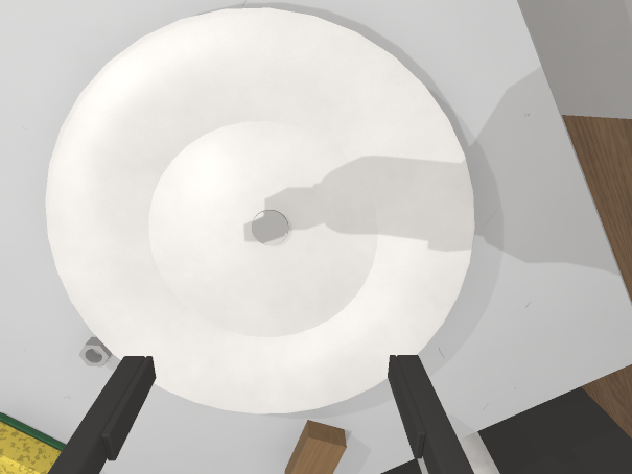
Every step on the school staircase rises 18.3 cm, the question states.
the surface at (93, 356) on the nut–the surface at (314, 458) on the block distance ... 19.3 cm
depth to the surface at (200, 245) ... 25.8 cm
